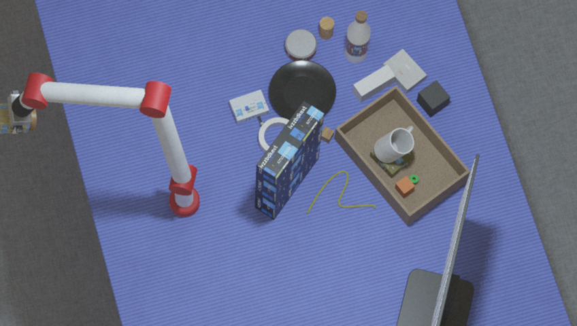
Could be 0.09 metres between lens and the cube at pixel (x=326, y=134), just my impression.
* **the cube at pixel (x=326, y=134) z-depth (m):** 4.87
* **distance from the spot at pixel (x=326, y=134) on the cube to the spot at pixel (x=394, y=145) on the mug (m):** 0.18
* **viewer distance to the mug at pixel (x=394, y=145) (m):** 4.85
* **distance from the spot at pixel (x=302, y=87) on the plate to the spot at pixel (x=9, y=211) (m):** 1.12
